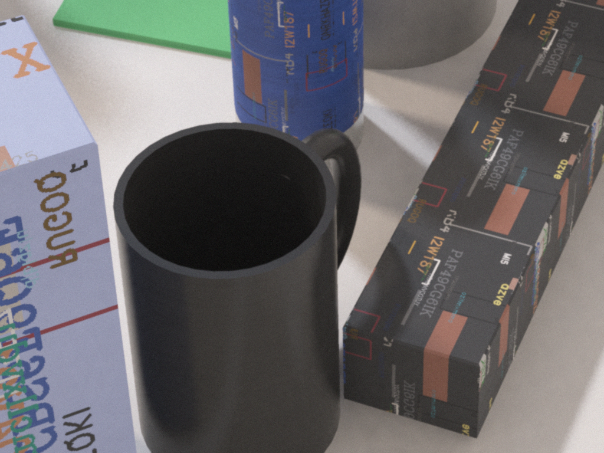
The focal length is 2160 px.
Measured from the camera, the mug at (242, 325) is 25.5 inches away.
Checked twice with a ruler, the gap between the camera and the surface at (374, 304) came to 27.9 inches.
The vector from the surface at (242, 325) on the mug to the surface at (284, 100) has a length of 6.1 inches.
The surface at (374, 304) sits 27.9 inches from the camera.
